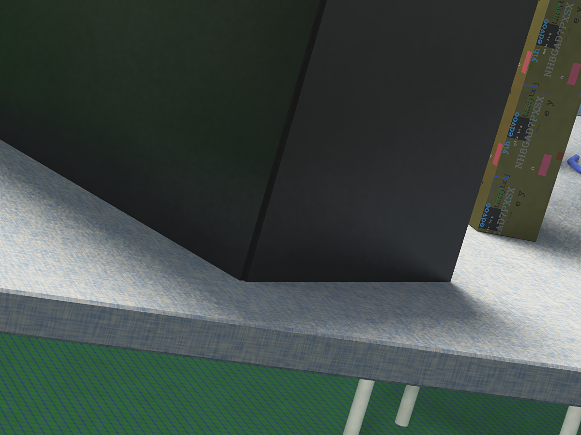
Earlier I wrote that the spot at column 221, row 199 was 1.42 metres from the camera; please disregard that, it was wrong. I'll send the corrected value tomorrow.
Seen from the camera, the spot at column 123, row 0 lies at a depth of 1.33 metres.
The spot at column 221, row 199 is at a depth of 1.25 metres.
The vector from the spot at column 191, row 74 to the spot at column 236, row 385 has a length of 2.64 metres.
